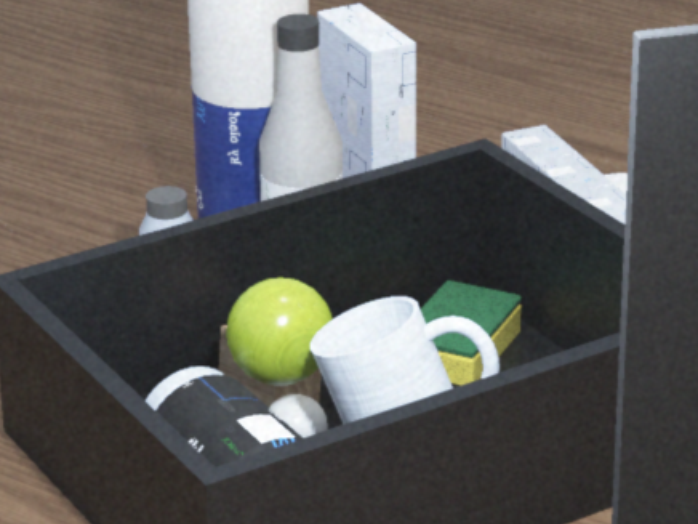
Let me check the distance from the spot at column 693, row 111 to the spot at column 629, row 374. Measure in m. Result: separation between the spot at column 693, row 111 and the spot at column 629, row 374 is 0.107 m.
The vector from the spot at column 693, row 111 to the spot at column 629, row 374 has a length of 0.107 meters.
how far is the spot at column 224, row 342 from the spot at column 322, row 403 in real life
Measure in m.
Taking depth into account, the spot at column 322, row 403 and the spot at column 224, row 342 are 0.064 meters apart.
